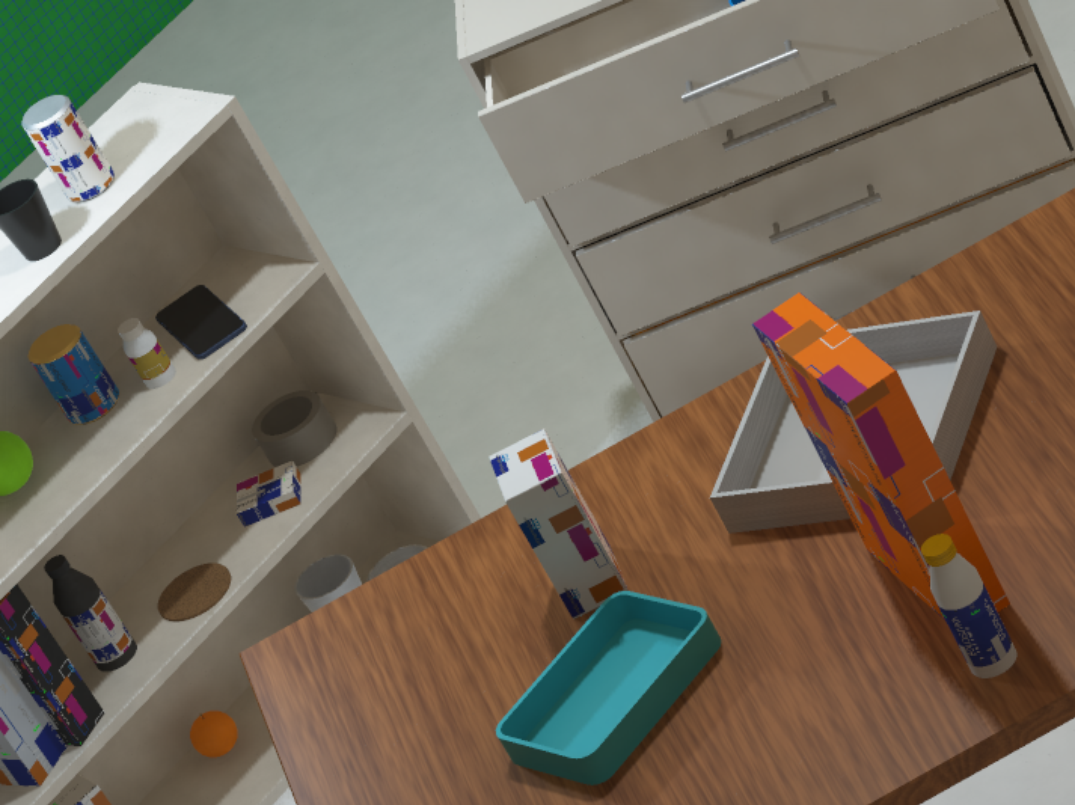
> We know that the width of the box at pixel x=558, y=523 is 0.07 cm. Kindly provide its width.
I think there's been a mix-up: it looks like 0.07 m, not 0.07 cm.
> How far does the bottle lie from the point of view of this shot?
roughly 3.71 m
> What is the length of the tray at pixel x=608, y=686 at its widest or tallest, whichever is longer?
roughly 0.22 m
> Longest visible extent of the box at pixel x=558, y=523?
roughly 0.18 m
